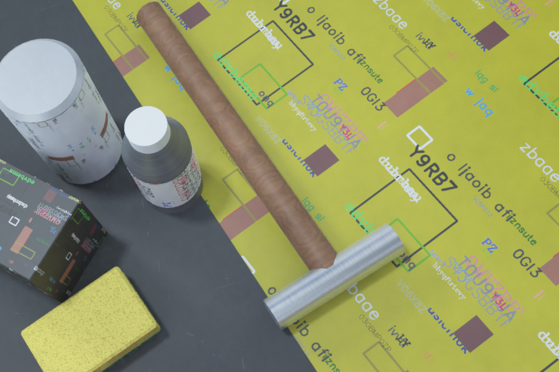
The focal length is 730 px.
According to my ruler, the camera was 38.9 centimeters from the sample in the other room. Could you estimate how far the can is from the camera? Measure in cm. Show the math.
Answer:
Physical size ≈ 6.4 cm
Endpoints: (26, 140), (93, 84)
Size in the image = √((93 - 26)² + (140 - 84)²) = 87 px
Depth = focal length · physical size / size in the image = 730 · 6.4 / 87 = 53.7 cm
